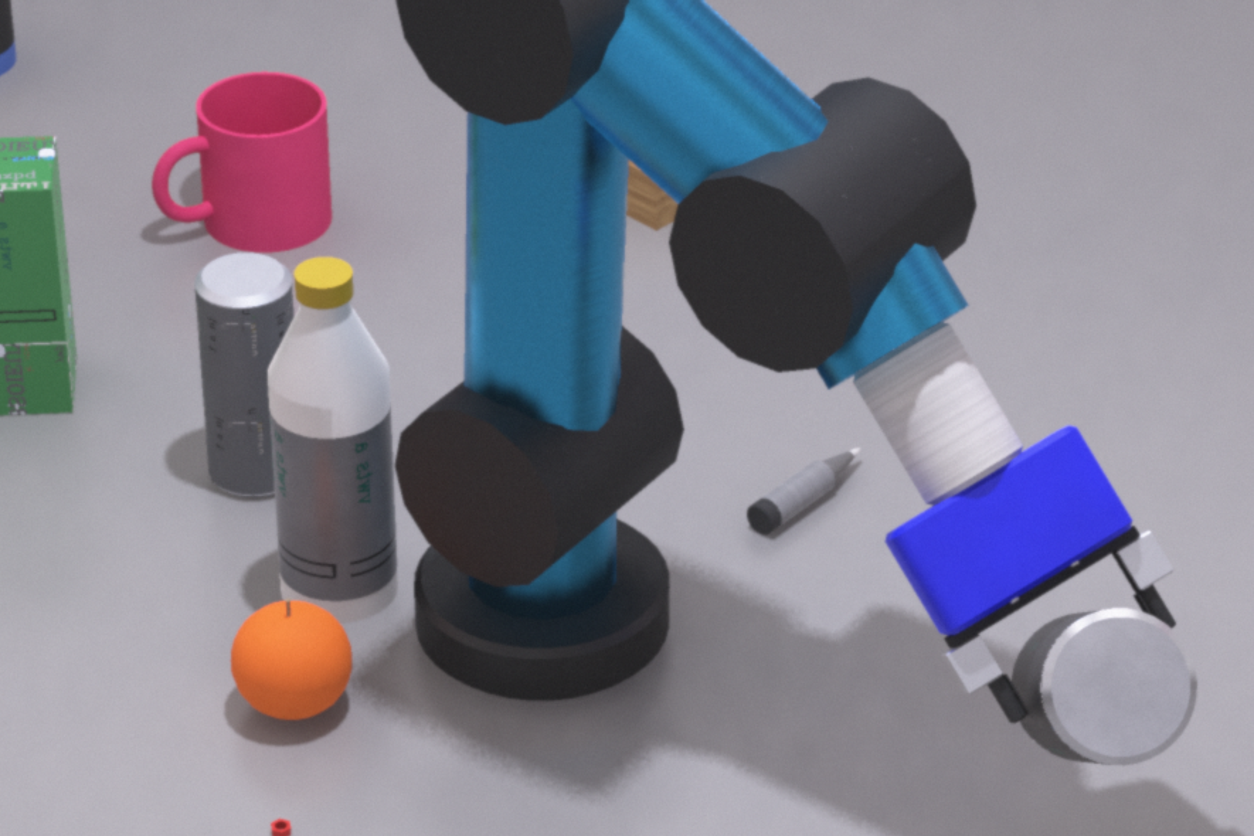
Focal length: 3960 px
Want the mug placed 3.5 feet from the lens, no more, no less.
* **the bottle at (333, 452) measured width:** 0.2 feet
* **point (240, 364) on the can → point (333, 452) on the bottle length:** 0.4 feet
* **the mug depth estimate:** 7.9 feet
